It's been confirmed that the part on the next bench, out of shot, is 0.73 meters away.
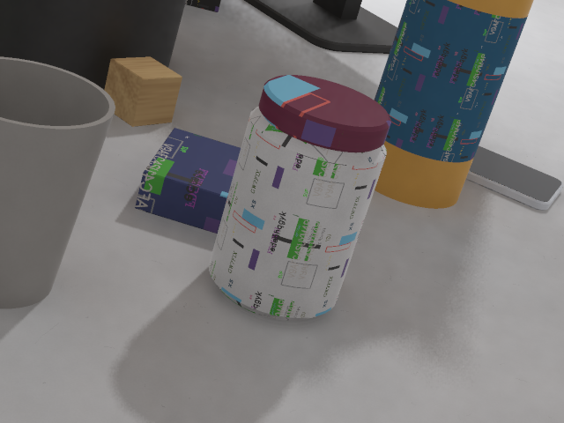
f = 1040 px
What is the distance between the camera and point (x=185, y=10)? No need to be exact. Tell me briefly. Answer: Estimated at 1.1 meters.
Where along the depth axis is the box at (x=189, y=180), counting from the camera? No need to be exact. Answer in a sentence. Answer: I'd say 0.66 meters.
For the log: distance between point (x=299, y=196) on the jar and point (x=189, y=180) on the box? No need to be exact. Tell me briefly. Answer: Roughly 0.13 meters in a straight line.
